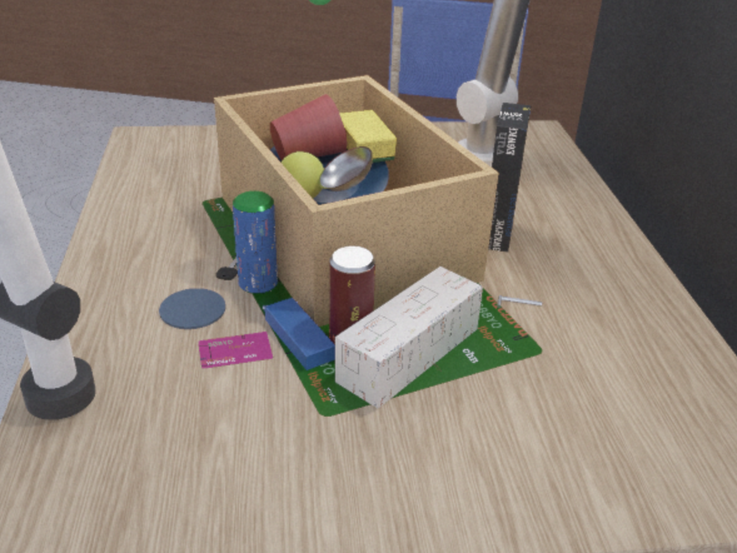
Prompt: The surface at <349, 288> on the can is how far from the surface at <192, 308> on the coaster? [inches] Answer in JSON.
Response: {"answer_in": 9.8}

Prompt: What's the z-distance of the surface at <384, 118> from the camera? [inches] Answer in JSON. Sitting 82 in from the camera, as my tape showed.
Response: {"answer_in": 82}

